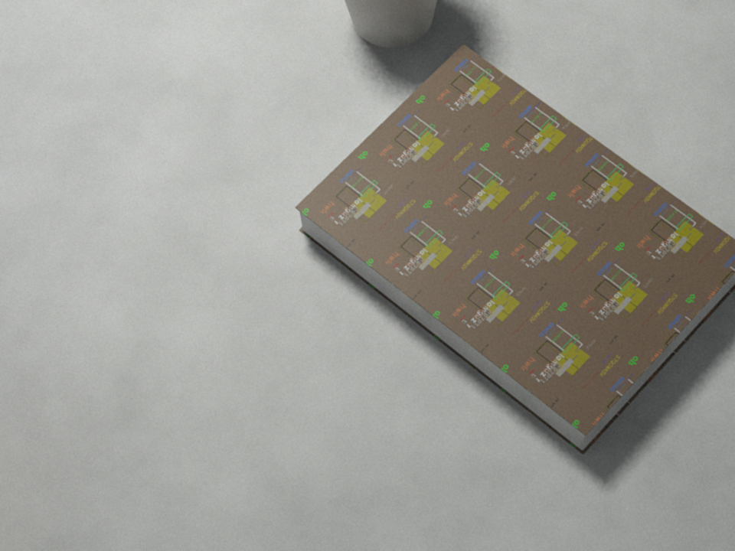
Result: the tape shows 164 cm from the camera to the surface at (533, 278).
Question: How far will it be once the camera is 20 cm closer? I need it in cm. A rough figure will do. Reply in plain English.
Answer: Going by the figure you gave, it's 144 cm.

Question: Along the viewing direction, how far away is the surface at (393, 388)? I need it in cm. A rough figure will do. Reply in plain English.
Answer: The z-distance from the camera to the surface at (393, 388) is 165 cm.

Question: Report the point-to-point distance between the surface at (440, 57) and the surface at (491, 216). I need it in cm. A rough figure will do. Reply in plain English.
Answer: A straight line from the surface at (440, 57) to the surface at (491, 216) would be 20 cm long.

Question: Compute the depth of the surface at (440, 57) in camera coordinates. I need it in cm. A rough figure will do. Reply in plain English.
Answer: Seen from the camera, the surface at (440, 57) lies at a depth of 179 cm.

